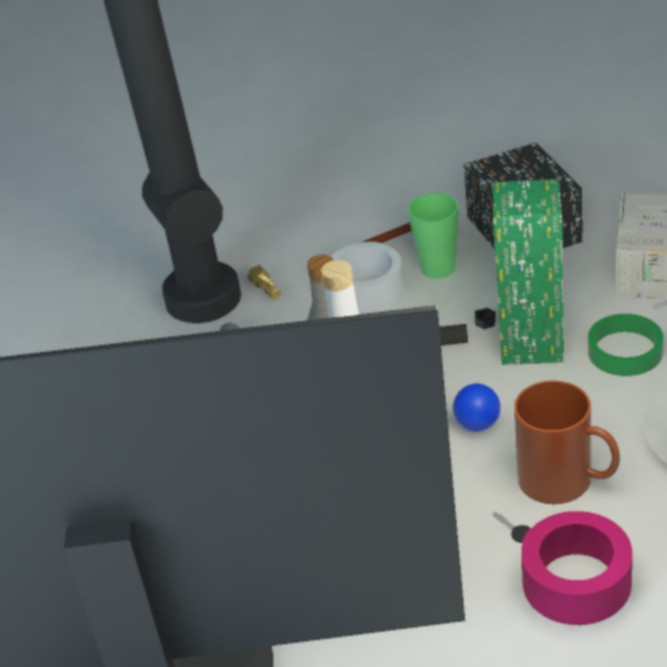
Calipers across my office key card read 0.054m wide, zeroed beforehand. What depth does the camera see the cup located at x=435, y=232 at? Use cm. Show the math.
Actual size ≈ 5.5 cm
Edge pixels: (414, 236), (456, 236)
Size in the image = 456 − 414 = 42 px
Focal length ≈ 1440 px
Depth = focal length × actual size ÷ size in the image = 1440 × 5.5 ÷ 42 = 188.6 cm
